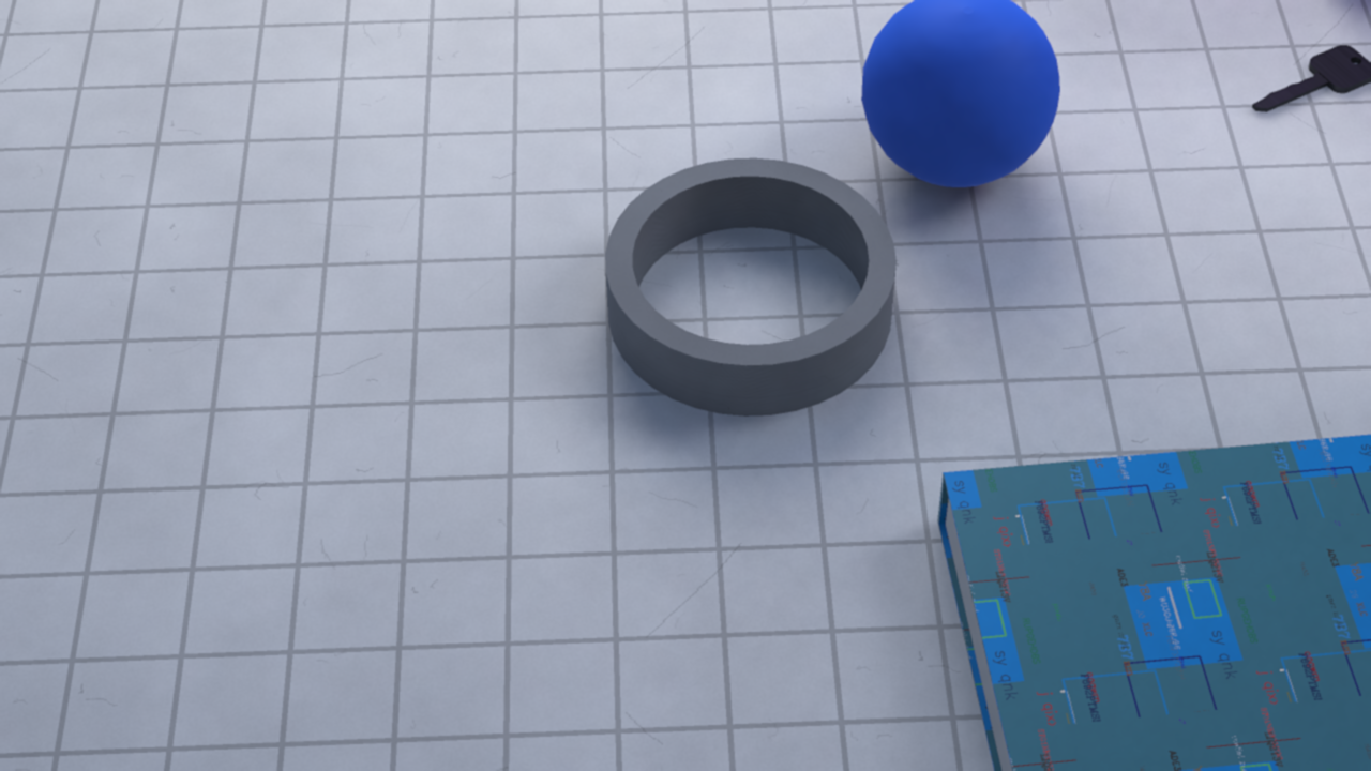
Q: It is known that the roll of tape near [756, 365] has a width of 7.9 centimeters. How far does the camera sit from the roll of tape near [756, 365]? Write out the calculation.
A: Real size ≈ 7.9 cm (your figure)
Opposite edges: (606, 287), (893, 287)
Apparent size = 893 − 606 = 287 px
Focal length ≈ 2310 px
Depth = focal length × real size / apparent size = 2310 × 7.9 / 287 = 63.6 cm
